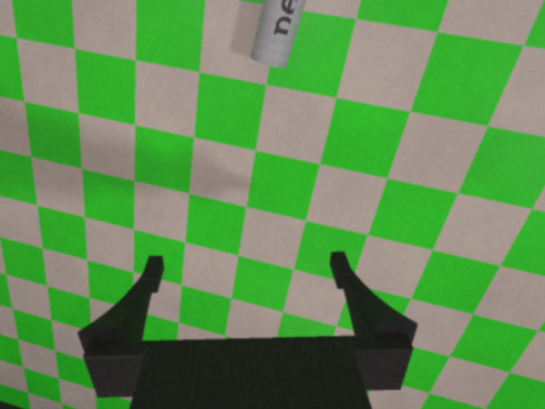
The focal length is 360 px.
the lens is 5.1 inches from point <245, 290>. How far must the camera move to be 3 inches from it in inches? 2.1
